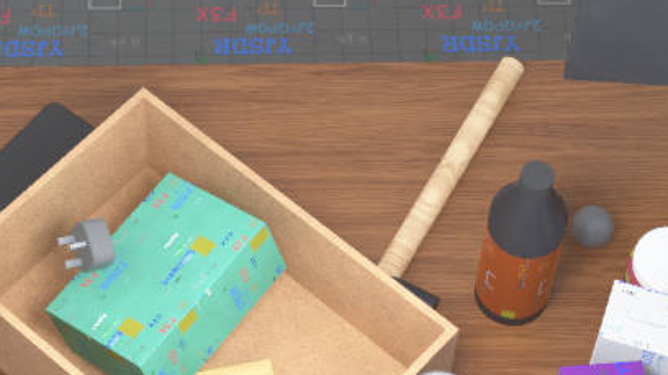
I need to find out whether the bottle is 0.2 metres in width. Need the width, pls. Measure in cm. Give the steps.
Distance ≈ 193.9 cm
Endpoints: (485, 233), (558, 252)
Apparent size = √((558 - 485)² + (252 - 233)²) = 75 px
Focal length ≈ 2180 px
Physical size = distance × apparent size / focal length = 193.9 × 75 / 2180 = 6.7 cm
